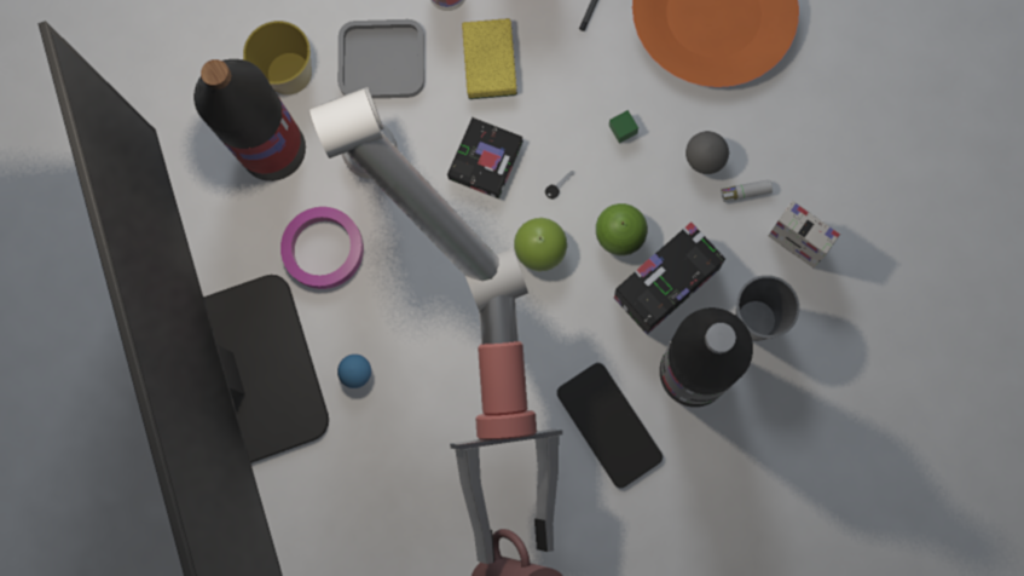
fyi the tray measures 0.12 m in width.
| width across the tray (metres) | 0.12 |
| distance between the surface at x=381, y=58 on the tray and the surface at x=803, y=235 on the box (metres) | 0.63 |
